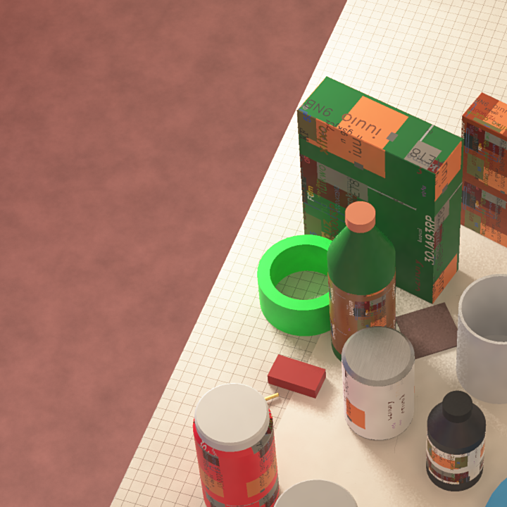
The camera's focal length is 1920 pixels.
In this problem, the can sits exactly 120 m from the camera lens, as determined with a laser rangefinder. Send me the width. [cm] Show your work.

120 m can't be right, so I'll go by the picture.
Distance ≈ 194.5 cm
Endpoints: (342, 383), (413, 383)
Apparent span = 413 - 342 = 71 px
Real span = distance · apparent span / focal length = 194.5 · 71 / 1920 = 7.2 cm
